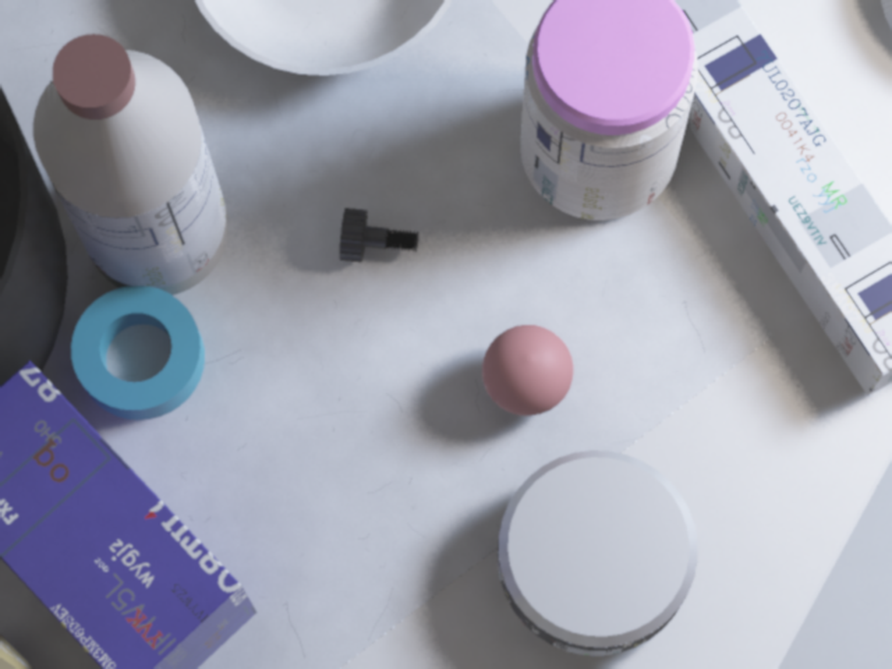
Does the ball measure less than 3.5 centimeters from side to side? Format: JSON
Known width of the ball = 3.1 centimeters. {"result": true}
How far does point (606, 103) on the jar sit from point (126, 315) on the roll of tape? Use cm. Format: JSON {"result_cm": 19.2}
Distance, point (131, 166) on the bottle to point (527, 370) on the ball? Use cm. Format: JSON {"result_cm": 15.9}
